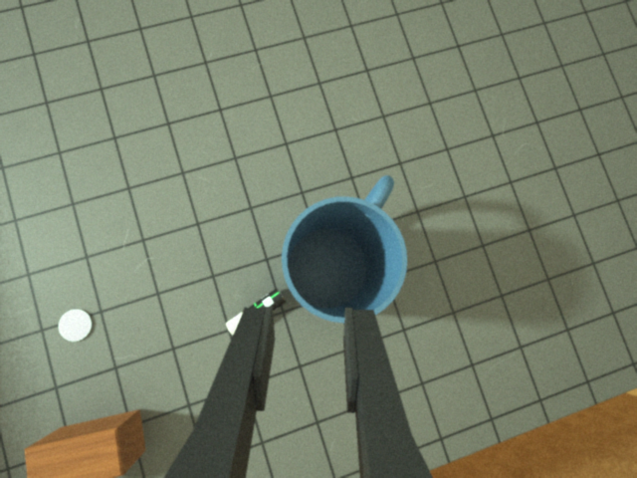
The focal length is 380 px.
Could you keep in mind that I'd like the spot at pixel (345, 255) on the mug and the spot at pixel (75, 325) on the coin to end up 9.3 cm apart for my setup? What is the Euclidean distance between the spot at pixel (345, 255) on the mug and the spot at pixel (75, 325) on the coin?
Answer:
22.9 cm.
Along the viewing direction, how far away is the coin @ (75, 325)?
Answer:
30.9 cm.
